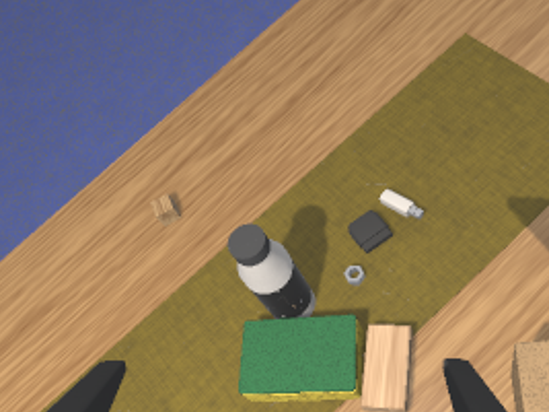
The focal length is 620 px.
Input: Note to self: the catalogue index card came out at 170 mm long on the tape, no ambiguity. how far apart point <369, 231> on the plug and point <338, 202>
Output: About 55 mm
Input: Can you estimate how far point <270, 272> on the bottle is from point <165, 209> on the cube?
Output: About 204 mm
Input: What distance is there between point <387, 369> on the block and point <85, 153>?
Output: About 1609 mm
